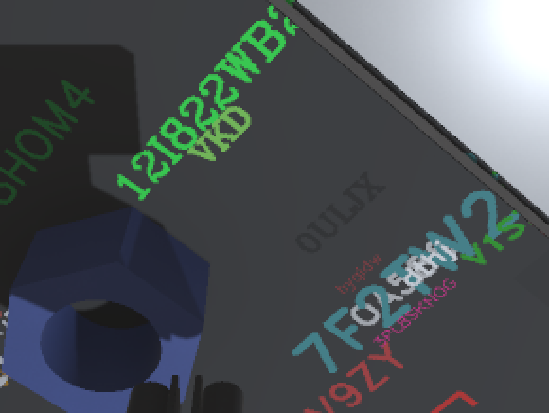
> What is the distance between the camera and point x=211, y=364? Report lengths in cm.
19.7 cm
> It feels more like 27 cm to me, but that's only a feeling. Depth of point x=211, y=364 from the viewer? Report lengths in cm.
19.7 cm
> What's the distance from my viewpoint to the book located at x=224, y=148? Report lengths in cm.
16.6 cm
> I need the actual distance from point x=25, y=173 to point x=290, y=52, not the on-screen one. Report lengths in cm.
6.2 cm
